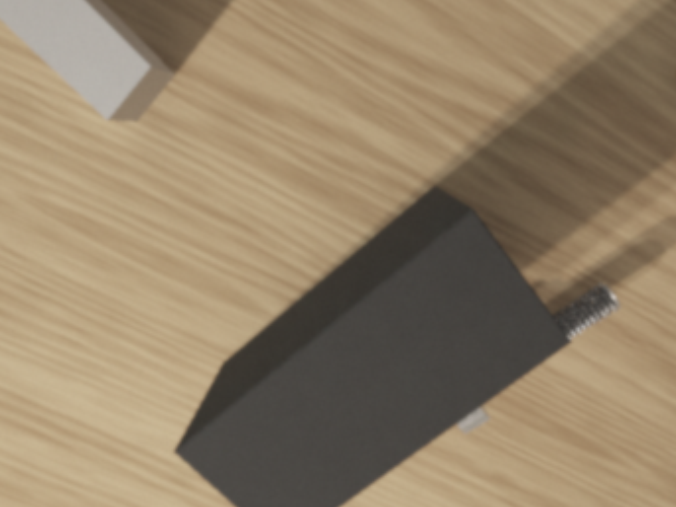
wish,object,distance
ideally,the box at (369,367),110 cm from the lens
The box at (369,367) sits 19 cm from the camera.
